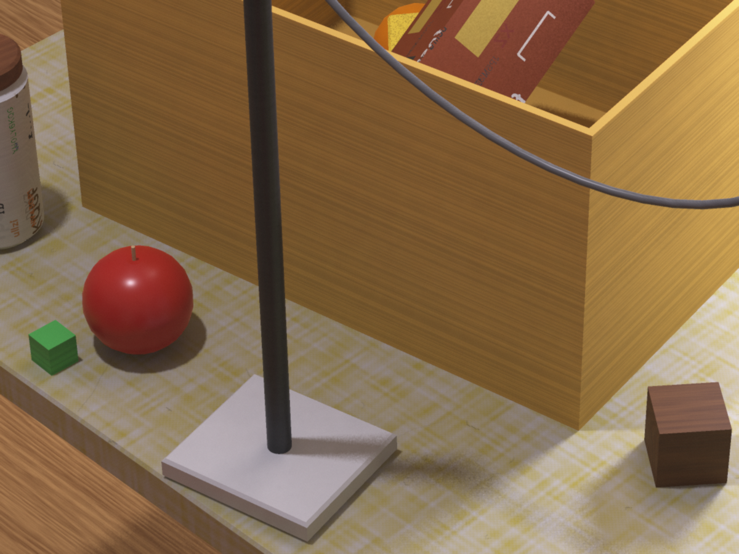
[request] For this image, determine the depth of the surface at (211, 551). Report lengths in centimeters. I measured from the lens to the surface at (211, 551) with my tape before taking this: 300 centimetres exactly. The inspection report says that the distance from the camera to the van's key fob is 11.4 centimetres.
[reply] 300 cm
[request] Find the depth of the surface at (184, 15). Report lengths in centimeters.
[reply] 203 cm
